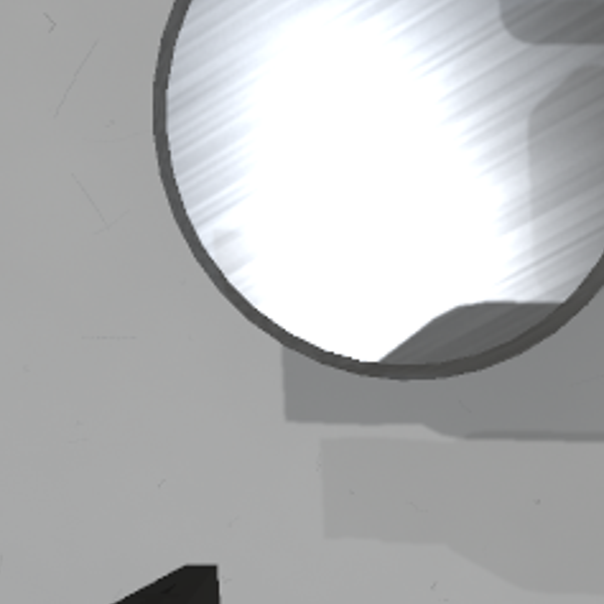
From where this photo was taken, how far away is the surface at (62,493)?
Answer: 0.206 m
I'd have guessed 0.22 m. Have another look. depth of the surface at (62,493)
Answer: 0.206 m
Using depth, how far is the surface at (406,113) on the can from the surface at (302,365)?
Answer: 0.069 m
